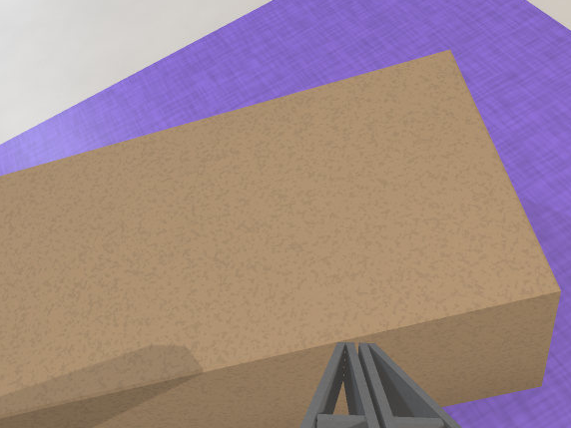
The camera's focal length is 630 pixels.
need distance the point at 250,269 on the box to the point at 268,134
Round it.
Just about 0.05 metres.
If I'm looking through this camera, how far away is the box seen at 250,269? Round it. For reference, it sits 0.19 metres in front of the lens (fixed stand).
The stated value is 0.19 metres.
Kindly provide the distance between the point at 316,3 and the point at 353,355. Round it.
0.29 metres
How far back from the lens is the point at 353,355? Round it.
It's 0.12 metres away.
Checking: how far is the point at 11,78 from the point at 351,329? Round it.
0.33 metres
